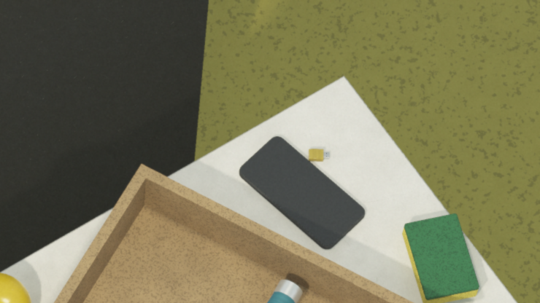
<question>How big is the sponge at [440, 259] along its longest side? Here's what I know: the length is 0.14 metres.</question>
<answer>0.14 metres.</answer>
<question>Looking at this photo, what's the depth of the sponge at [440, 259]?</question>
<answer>4.23 metres.</answer>
